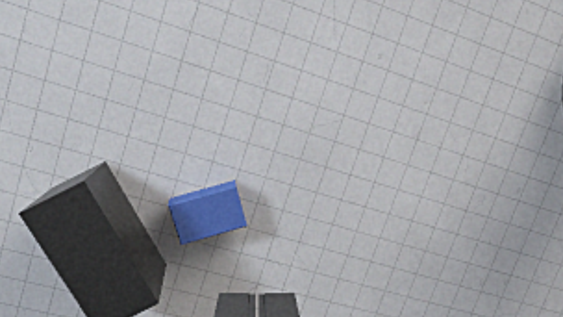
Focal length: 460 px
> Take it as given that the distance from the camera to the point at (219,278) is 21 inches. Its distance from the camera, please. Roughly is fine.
No need to estimate: it's 21 inches.
